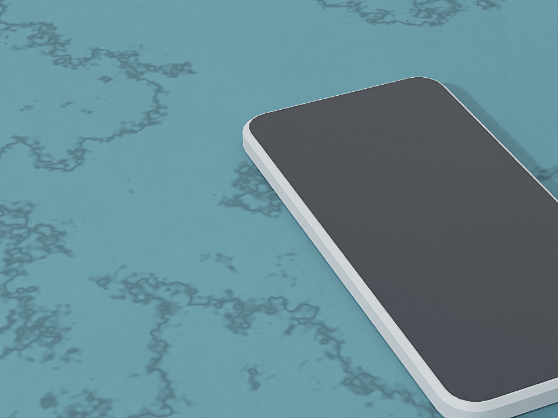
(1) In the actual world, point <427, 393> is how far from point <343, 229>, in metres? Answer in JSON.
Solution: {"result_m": 0.066}
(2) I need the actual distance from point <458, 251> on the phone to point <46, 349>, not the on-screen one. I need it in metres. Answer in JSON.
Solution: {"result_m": 0.117}
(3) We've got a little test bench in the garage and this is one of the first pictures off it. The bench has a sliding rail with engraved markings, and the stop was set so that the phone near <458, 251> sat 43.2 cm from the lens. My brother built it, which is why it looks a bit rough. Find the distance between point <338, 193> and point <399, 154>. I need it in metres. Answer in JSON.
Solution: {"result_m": 0.028}
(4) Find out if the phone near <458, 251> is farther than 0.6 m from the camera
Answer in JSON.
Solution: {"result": false}
